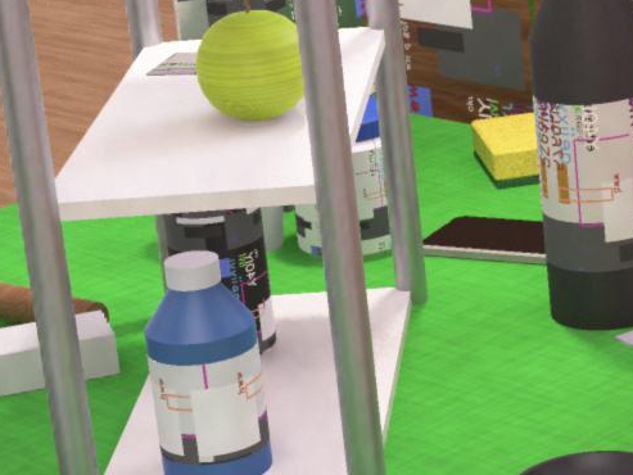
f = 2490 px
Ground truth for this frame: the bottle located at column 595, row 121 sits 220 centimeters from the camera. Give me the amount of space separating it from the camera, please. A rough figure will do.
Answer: No need to estimate: it's 220 centimeters.
